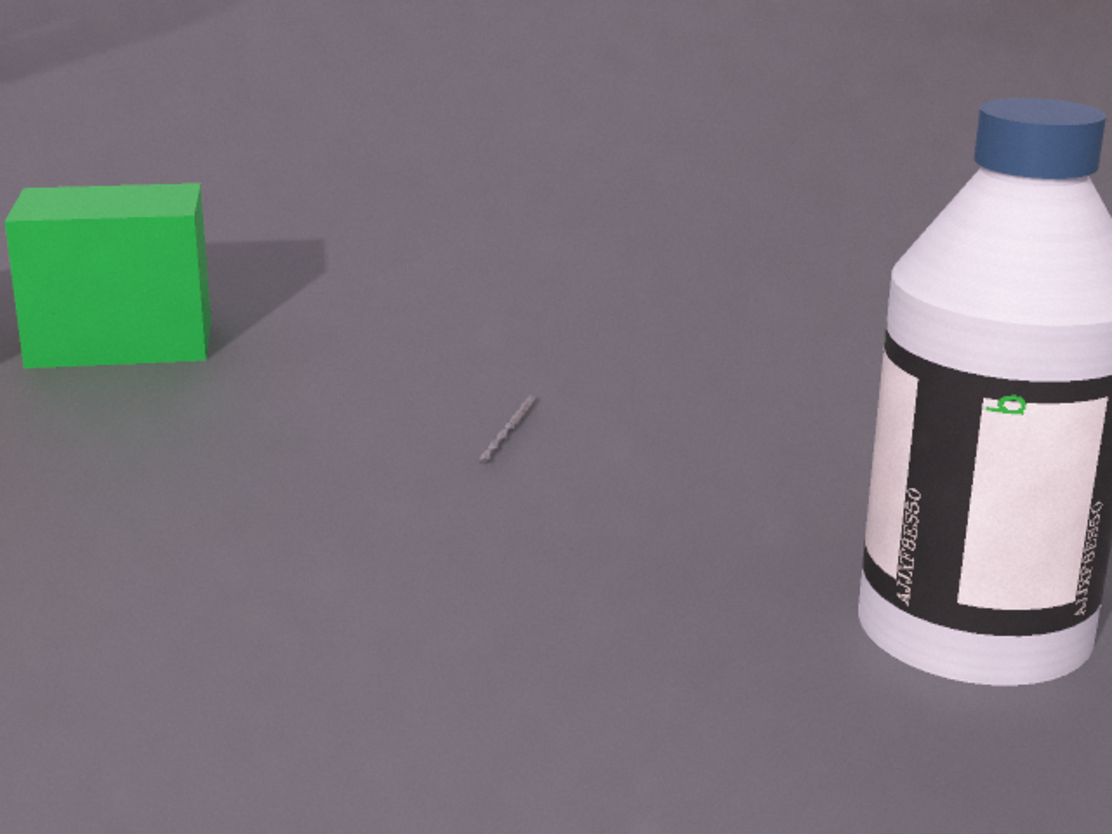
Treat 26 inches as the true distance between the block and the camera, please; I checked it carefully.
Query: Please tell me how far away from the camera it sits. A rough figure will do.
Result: 26 inches.
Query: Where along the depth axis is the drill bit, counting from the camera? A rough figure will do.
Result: Approx. 24 inches.
